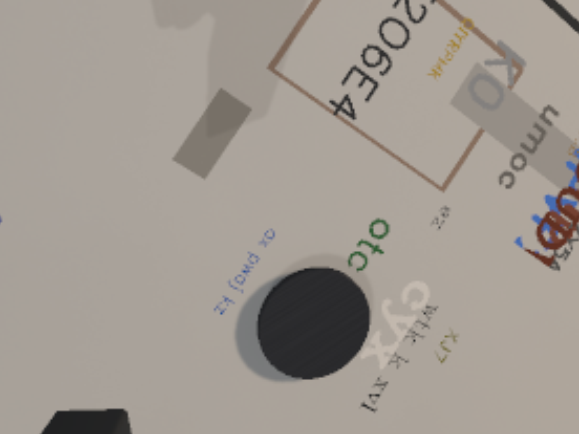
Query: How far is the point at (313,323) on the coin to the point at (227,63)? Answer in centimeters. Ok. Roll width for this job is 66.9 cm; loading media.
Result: approximately 5.3 centimetres
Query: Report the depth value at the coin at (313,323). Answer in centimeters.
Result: approximately 12.4 centimetres
